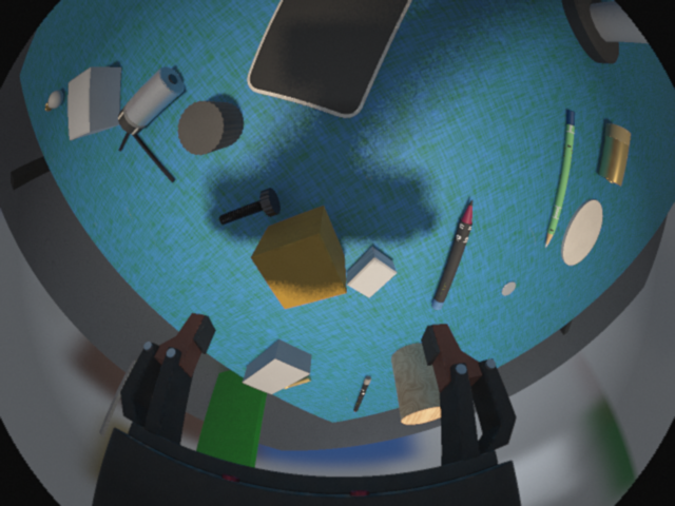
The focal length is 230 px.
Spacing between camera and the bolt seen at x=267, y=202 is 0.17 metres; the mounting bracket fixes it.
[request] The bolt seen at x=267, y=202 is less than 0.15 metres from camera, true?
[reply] No
